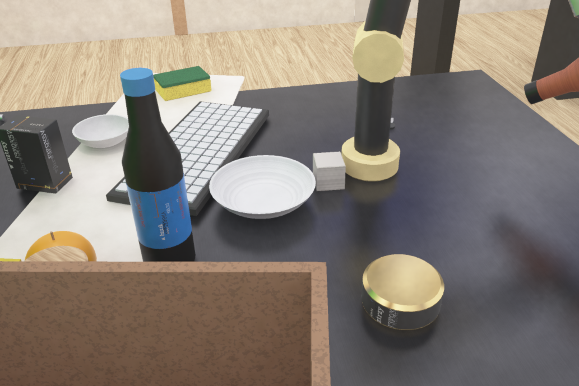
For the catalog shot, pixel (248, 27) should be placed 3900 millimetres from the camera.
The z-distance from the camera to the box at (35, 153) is 738 millimetres.
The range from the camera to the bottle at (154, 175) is 557 millimetres.
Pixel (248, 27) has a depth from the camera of 3642 millimetres.
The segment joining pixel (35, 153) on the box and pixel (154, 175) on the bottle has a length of 271 millimetres.
